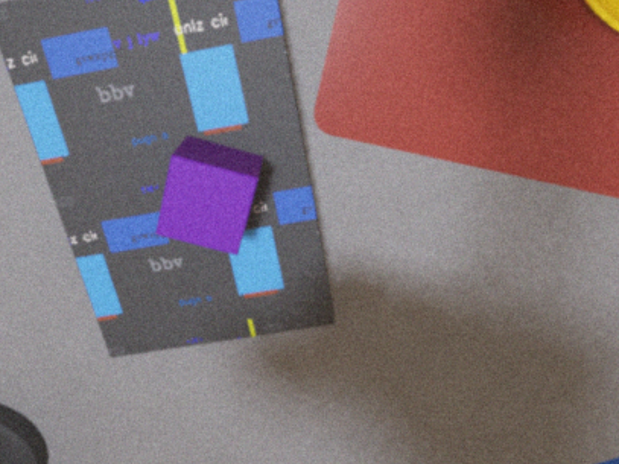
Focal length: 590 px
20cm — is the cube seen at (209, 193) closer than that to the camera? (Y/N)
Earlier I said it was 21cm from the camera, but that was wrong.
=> N.
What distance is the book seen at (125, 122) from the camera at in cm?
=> Roughly 33cm.
